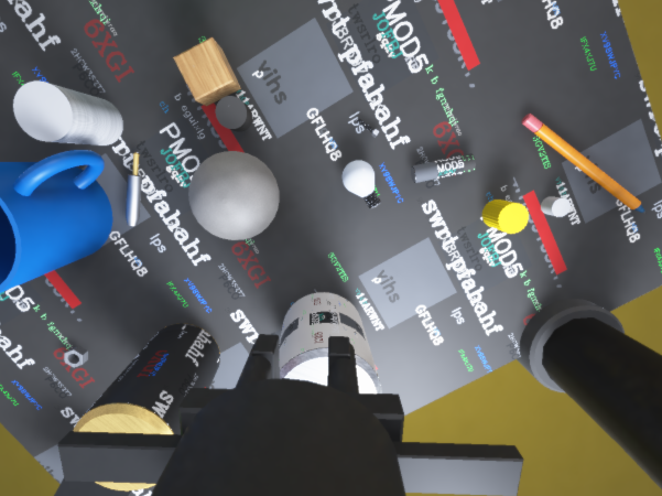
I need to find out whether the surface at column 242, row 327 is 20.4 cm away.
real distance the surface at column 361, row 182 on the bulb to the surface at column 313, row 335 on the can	12.3 cm.
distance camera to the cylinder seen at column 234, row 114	27 cm.
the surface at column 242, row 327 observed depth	33.9 cm.
